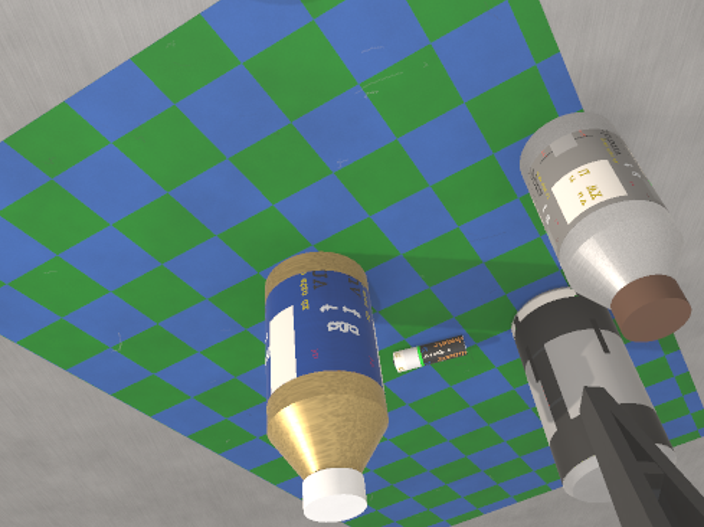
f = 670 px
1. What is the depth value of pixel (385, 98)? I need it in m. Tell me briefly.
Around 0.322 meters.
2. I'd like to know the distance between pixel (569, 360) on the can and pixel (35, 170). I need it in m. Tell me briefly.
roughly 0.31 meters
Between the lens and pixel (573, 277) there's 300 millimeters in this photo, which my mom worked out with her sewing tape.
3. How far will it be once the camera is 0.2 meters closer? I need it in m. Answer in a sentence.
That comes to 0.1 meters.
